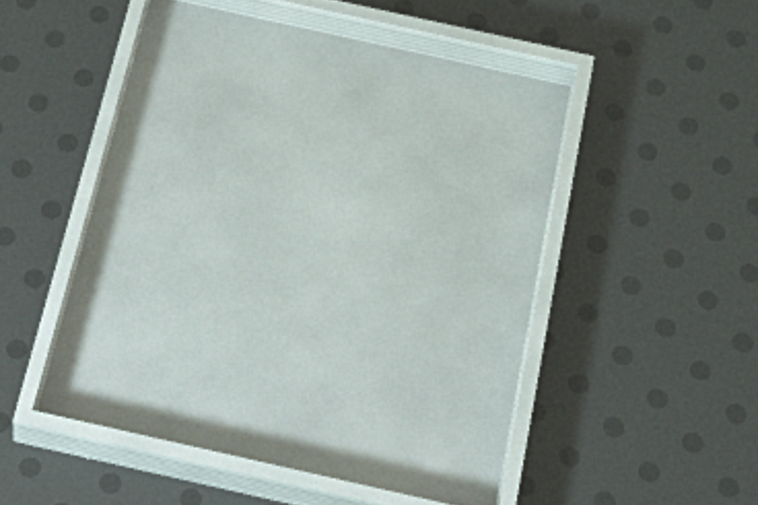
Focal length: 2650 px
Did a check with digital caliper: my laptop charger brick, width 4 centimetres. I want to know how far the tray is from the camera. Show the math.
Actual span: about 20.2 cm
Edge pixels: (75, 198), (551, 304)
Span in the image = sqrt((551 - 75)^2 + (304 - 198)^2) = 488 px
Depth = focal length * actual span / span in the image = 2650 * 20.2 / 488 = 109.7 cm
